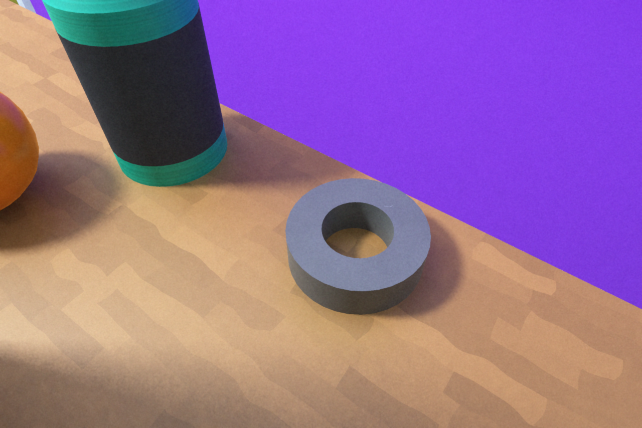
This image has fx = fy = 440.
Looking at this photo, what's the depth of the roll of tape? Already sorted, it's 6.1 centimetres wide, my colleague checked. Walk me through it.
Physical size = 6.1 cm (as stated)
Opposite edges: (287, 246), (429, 246)
Size in pixels = 429 − 287 = 142 px
Depth = focal length × physical size / size in pixels = 440 × 6.1 / 142 = 18.9 cm
